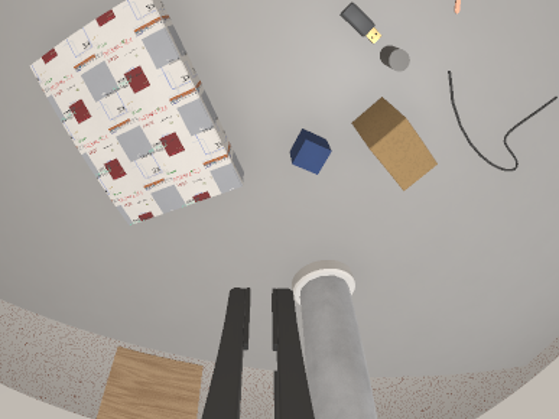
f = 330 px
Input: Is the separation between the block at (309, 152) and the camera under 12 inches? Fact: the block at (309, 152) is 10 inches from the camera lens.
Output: Yep
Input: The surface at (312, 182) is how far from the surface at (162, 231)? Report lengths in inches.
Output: 6 inches
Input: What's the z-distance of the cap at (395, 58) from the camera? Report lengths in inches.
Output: 9 inches
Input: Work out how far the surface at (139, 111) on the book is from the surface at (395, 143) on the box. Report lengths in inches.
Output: 7 inches
